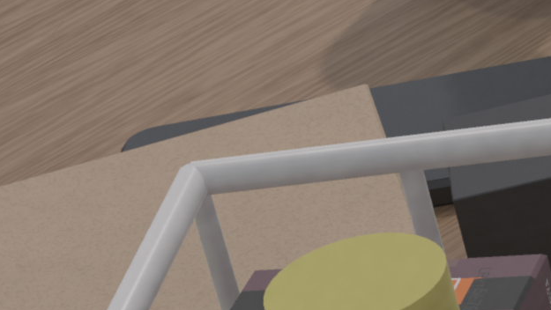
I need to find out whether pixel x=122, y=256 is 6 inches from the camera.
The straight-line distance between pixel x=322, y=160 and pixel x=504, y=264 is 3 inches.
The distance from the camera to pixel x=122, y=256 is 36 inches.
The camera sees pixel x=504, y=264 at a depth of 28 inches.
